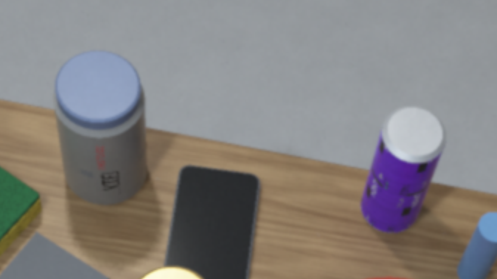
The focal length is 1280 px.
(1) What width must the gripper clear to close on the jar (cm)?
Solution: 7 cm
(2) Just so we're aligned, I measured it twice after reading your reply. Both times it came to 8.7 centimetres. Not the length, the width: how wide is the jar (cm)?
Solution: 8.7 cm
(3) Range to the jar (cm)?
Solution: 124.3 cm
